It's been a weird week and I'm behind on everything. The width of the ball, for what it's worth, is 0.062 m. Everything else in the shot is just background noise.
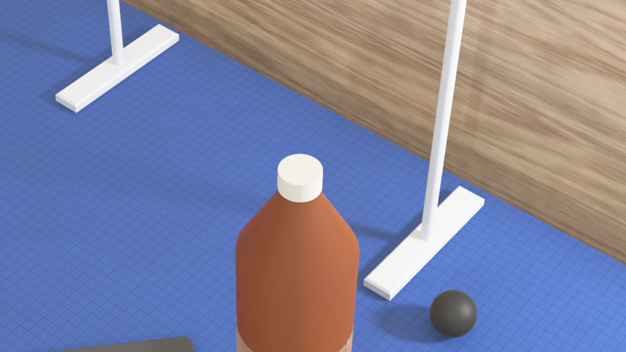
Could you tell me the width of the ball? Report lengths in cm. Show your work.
Actual size ≈ 6.2 cm (from the question)
So the width is 6.2 cm.
